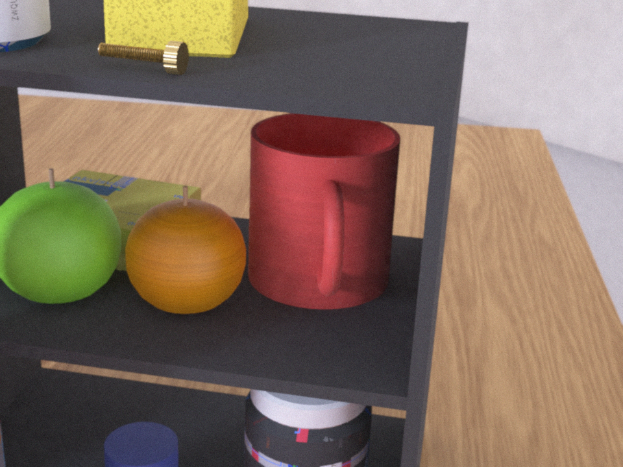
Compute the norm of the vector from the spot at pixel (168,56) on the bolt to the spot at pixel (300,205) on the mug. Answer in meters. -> 0.118m
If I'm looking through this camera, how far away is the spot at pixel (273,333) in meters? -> 0.487m
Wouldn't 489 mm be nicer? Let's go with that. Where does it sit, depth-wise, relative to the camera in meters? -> 0.487m
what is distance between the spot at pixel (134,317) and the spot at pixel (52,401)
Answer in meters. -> 0.202m
